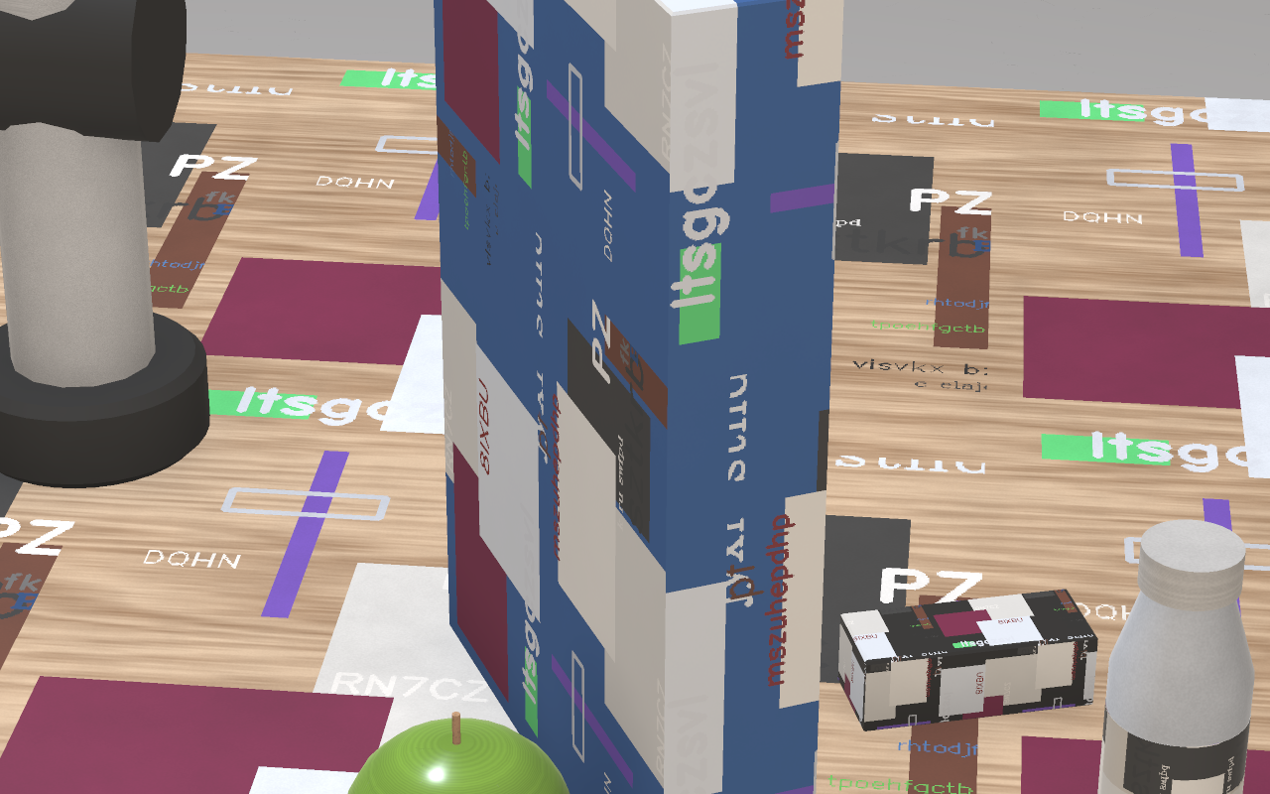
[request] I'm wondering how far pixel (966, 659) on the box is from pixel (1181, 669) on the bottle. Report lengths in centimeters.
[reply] Around 16.2 cm
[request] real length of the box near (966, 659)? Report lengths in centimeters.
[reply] Around 8.7 cm
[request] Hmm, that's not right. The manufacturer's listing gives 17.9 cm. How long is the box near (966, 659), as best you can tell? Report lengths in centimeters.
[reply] 17.9 cm
